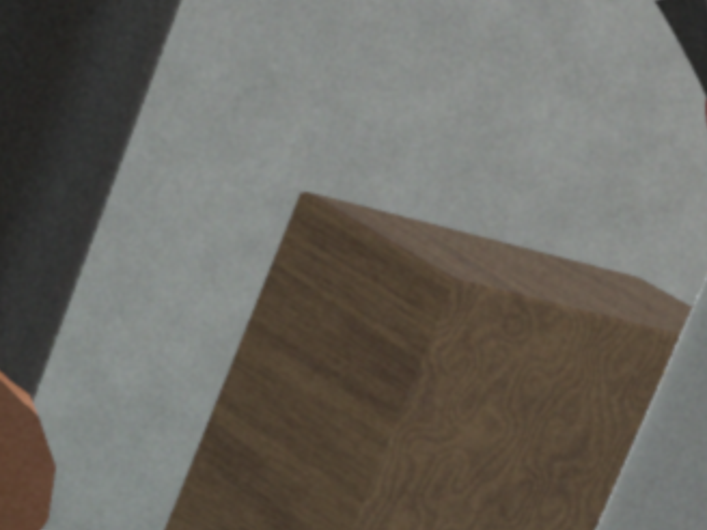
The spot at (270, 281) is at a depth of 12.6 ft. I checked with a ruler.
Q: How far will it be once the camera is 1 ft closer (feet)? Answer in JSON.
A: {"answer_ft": 11.6}
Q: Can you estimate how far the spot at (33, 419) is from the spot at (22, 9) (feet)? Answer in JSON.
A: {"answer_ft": 0.6}
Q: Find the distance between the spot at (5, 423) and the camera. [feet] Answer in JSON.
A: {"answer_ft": 5.6}
